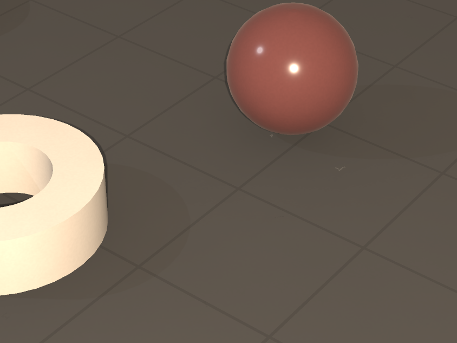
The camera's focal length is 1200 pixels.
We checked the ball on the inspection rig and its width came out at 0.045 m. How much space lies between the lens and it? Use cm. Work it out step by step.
Physical span ≈ 4.5 cm, as given
Opposite edges: (226, 68), (358, 68)
Span in the image = 358 - 226 = 132 px
Distance = focal length × physical span / span in the image = 1200 × 4.5 / 132 = 40.9 cm
